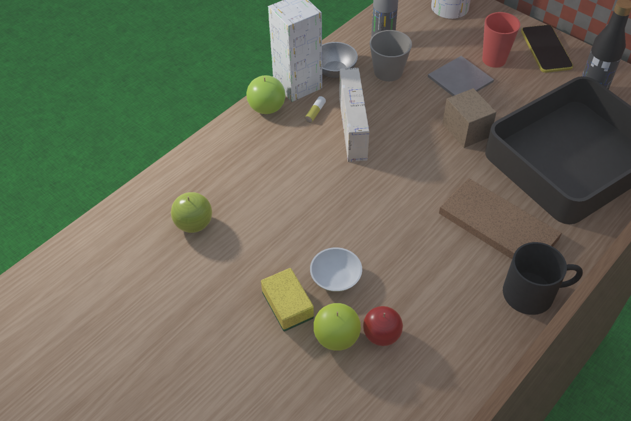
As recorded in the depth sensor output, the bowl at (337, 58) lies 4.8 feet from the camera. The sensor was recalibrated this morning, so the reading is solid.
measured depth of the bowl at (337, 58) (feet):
4.8
